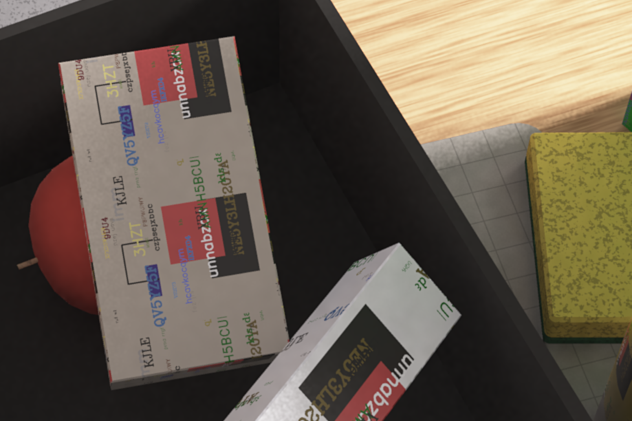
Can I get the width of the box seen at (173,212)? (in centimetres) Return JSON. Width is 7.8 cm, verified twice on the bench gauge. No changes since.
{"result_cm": 7.8}
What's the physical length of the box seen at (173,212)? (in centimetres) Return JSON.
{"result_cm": 14.4}
